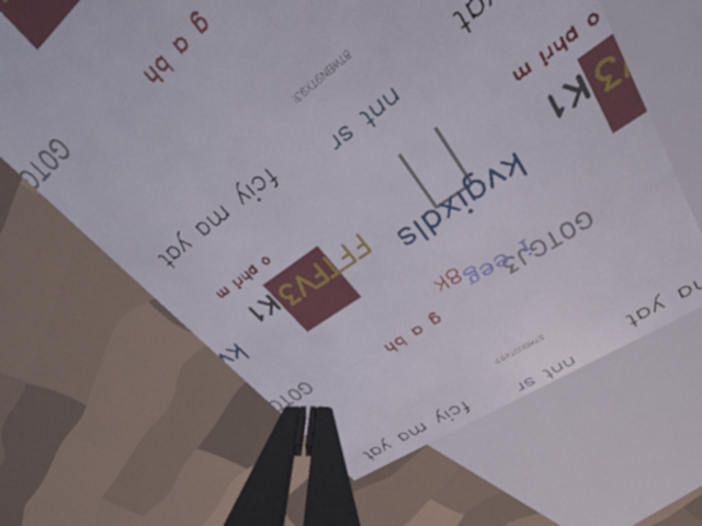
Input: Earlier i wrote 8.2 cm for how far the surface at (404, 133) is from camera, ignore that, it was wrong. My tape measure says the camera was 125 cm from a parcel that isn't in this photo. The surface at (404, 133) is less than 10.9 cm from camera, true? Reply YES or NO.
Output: NO
